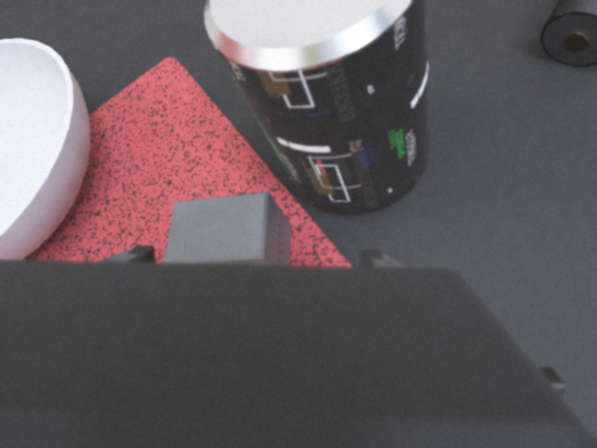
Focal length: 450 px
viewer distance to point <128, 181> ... 27.5 centimetres.
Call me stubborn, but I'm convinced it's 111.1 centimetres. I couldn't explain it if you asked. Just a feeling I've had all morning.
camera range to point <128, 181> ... 27.5 centimetres.
